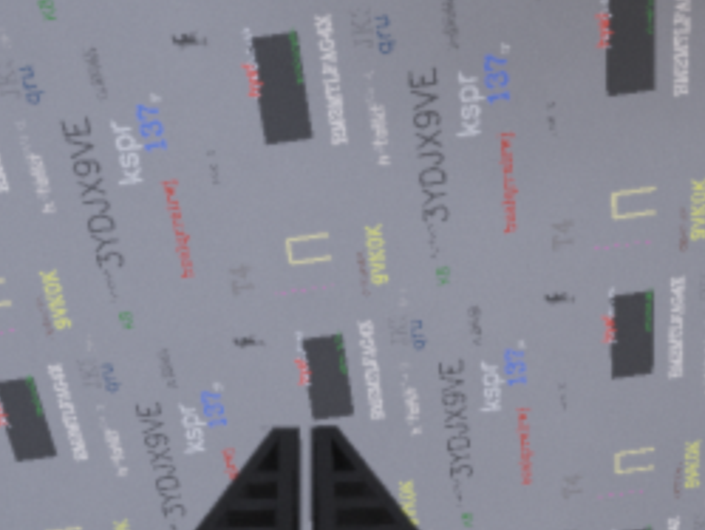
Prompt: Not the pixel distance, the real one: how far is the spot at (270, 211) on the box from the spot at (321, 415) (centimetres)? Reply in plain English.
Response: Measured in 3D, the distance from the spot at (270, 211) on the box to the spot at (321, 415) is 5.3 cm.

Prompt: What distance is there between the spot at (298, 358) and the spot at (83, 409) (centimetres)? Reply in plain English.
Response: The direct distance between the spot at (298, 358) and the spot at (83, 409) works out to 5 cm.

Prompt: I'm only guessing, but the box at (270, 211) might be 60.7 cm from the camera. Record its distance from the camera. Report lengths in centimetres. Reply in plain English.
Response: The distance from the camera to the box at (270, 211) is 21.7 cm.

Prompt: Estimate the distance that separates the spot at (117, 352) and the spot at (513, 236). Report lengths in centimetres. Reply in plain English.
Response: The straight-line distance between the spot at (117, 352) and the spot at (513, 236) is 9 cm.

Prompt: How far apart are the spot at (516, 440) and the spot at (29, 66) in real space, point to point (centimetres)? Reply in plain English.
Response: Between the spot at (516, 440) and the spot at (29, 66), the distance is 13.8 cm.

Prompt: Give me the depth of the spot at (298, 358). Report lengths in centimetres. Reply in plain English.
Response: The depth at the spot at (298, 358) is 23.5 cm.

